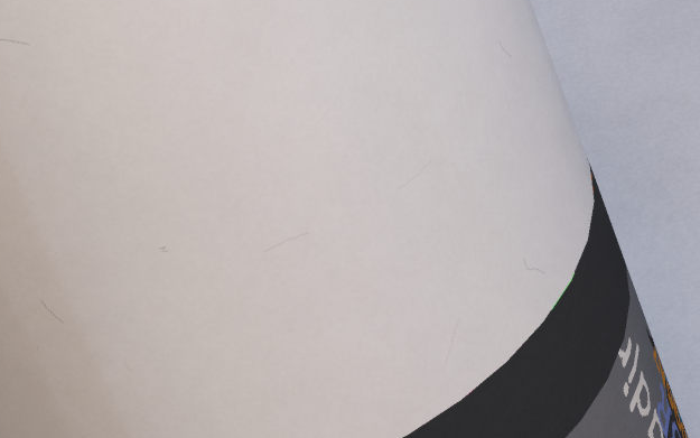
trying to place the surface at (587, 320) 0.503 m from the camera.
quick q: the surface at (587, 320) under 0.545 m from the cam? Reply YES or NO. NO
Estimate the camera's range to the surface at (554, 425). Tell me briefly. It's roughly 0.643 m from the lens.
